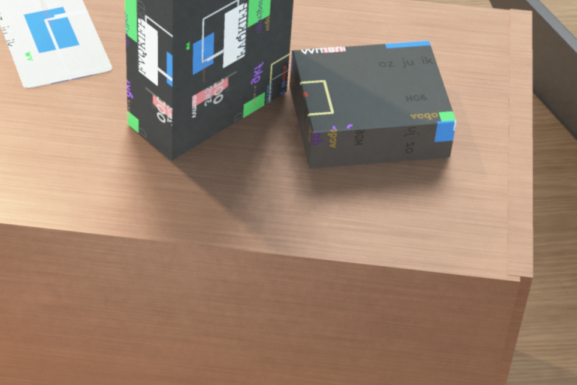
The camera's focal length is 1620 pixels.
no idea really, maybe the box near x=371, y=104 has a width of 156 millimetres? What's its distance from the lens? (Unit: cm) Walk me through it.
True span ~ 8.6 cm
Edge pixels: (295, 109), (448, 97)
Span in pixels = sqrt((448 - 295)**2 + (109 - 97)**2) = 153 px
Distance from the camera = focal length * true span / span in pixels = 1620 * 8.6 / 153 = 91.1 cm
